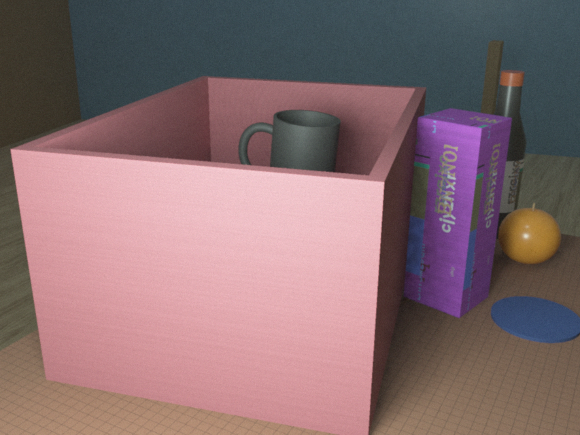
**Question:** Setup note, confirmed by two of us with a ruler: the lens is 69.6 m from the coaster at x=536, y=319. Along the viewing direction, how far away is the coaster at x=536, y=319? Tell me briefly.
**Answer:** About 69.6 cm, going by the photo. Is 69.6 m a typo?

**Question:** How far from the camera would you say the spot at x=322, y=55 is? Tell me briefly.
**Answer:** It's about 429.9 cm away.

